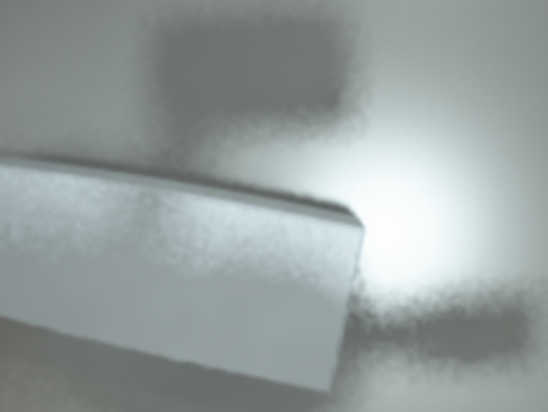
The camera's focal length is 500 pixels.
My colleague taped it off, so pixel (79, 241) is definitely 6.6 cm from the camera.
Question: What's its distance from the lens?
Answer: 6.6 cm.

